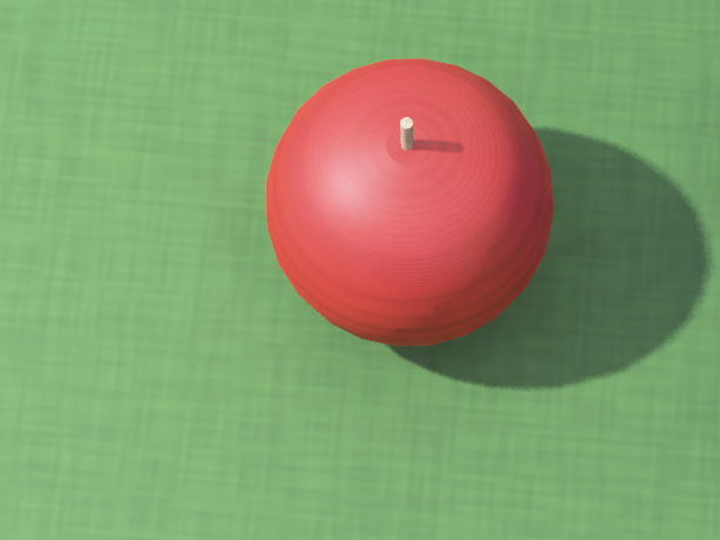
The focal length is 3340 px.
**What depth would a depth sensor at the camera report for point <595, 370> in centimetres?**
71.7

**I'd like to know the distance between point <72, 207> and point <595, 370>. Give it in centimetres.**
12

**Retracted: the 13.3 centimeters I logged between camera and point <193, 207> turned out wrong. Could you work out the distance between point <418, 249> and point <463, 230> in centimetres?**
1

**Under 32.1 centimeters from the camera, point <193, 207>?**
nope

